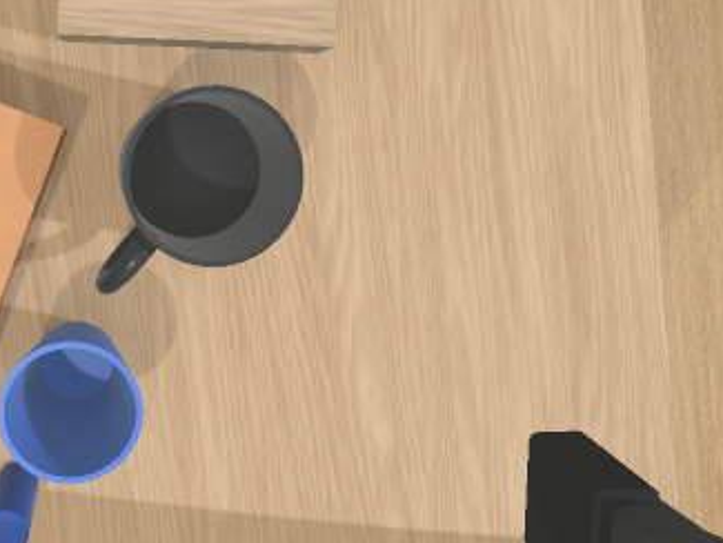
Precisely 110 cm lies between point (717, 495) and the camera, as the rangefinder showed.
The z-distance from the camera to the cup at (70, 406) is 37 cm.
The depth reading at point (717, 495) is 110 cm.
